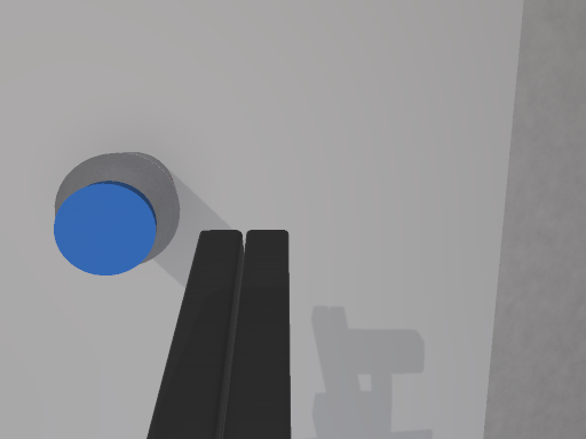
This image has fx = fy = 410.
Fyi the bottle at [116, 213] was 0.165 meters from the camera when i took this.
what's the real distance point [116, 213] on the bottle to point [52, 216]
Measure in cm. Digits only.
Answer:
18.6
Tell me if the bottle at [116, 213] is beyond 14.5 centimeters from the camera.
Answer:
yes
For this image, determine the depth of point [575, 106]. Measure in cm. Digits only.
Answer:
179.5
